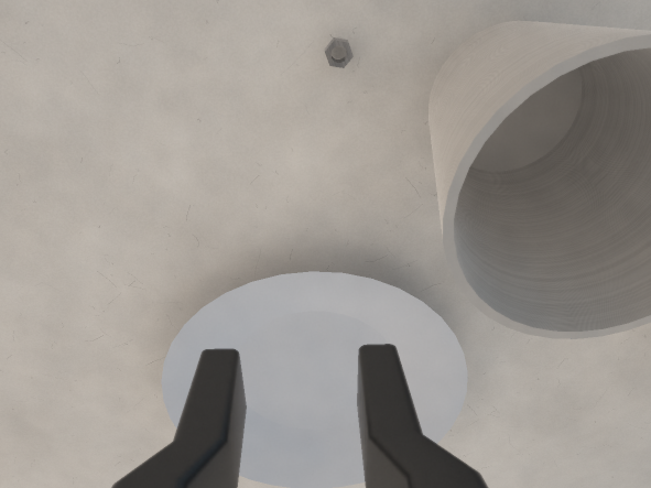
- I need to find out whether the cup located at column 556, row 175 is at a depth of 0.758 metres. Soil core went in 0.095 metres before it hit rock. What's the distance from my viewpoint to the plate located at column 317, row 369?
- approximately 0.298 metres
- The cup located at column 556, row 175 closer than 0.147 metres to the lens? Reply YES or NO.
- NO
